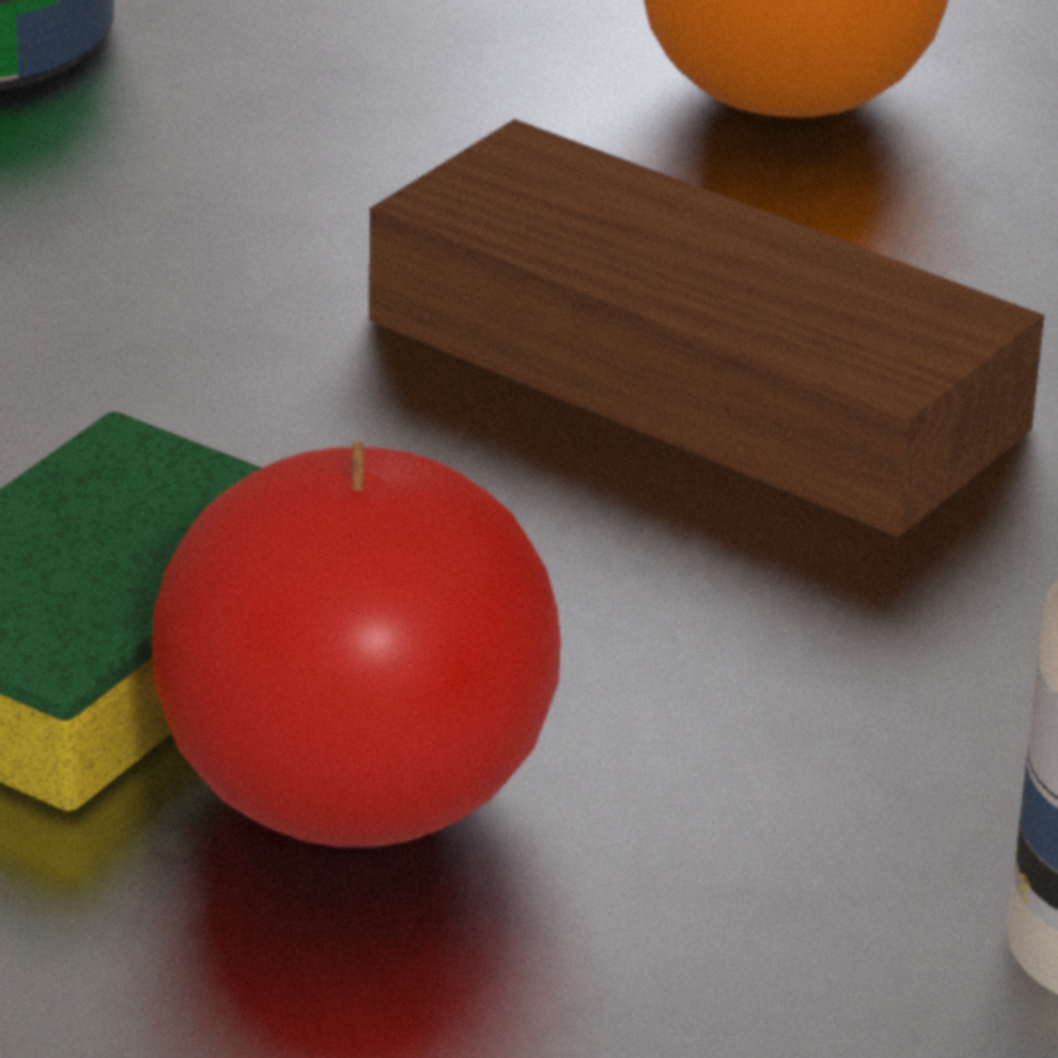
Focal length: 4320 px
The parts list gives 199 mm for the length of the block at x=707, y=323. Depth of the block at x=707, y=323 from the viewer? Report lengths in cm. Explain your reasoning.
Real span ~ 19.9 cm (given)
Edges: (375, 204), (1015, 442)
Apparent span = sqrt((1015 - 375)**2 + (442 - 204)**2) = 683 px
Depth = focal length * real span / apparent span = 4320 * 19.9 / 683 = 125.9 cm
